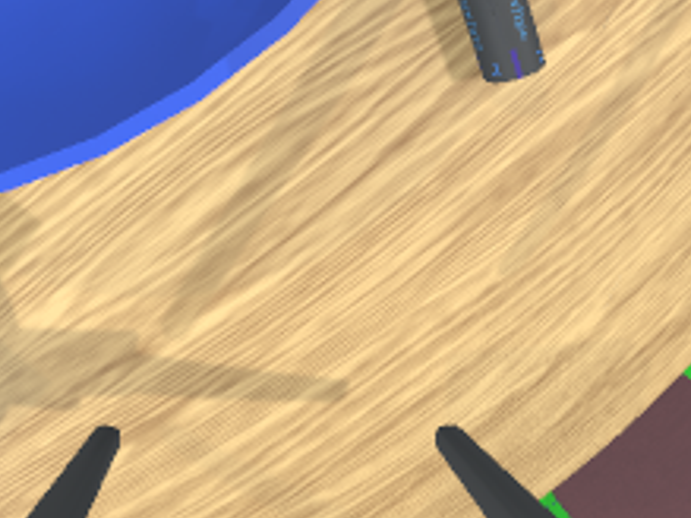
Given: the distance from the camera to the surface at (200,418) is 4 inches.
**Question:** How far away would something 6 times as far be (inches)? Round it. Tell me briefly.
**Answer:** Going by the figure you gave, it's 24 inches.

